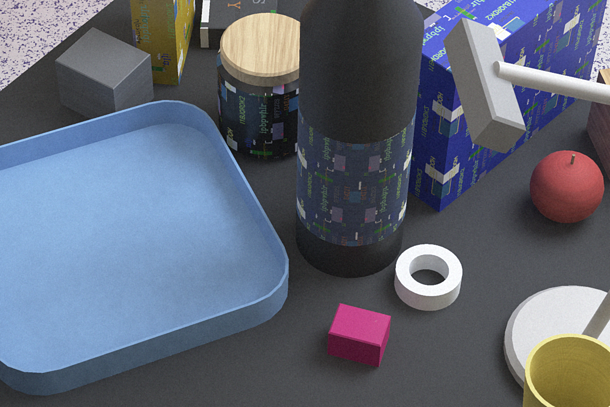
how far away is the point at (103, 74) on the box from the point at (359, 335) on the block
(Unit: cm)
33.3 cm
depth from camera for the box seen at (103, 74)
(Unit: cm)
127.5 cm
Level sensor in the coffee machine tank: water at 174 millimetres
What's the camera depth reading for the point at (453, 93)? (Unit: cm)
114.5 cm
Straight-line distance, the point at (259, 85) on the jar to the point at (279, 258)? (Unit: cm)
14.2 cm
